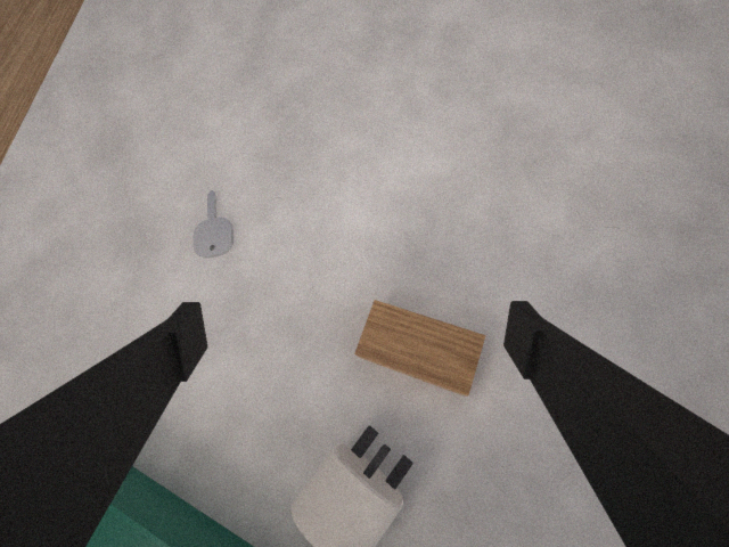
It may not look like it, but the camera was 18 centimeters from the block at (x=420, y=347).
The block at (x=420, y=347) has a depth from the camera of 18 centimeters.
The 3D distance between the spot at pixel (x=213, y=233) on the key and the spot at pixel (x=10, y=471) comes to 18 centimeters.
